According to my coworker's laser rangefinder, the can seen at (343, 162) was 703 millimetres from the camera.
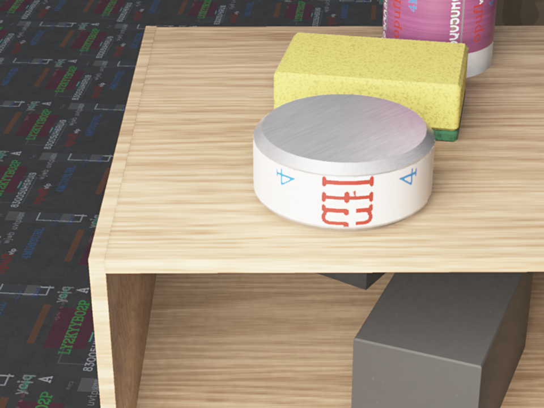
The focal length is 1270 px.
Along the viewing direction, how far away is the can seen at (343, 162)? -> 703 millimetres
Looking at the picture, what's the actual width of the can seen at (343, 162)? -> 103 millimetres
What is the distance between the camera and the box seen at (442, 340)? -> 774 millimetres
